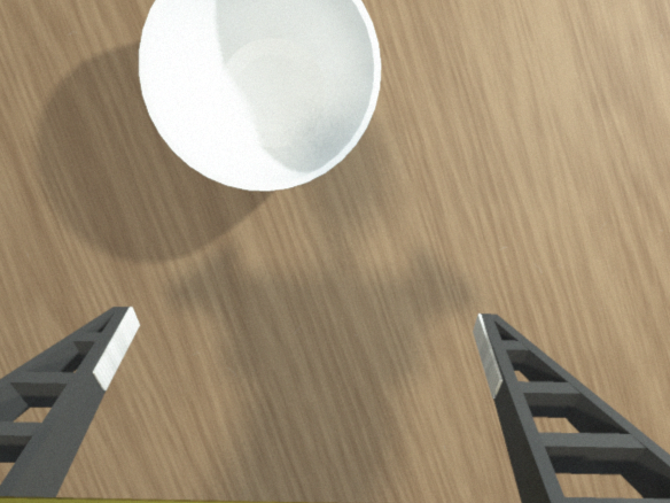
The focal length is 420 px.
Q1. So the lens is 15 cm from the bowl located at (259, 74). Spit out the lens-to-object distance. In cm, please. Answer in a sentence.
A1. Along the camera's viewing axis, the bowl located at (259, 74) is 15 cm out.

